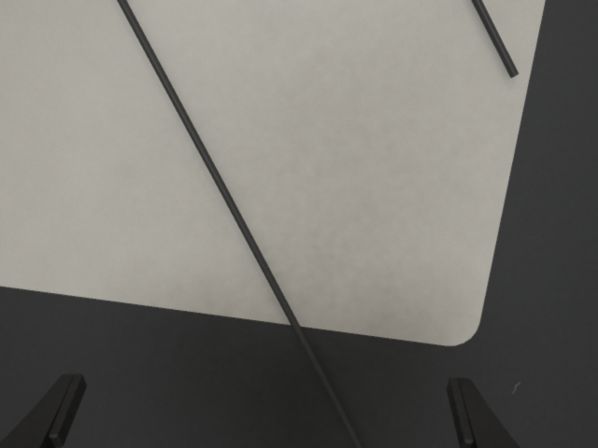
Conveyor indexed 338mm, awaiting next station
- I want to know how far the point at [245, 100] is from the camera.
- Roughly 198mm
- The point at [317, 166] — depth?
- Roughly 202mm
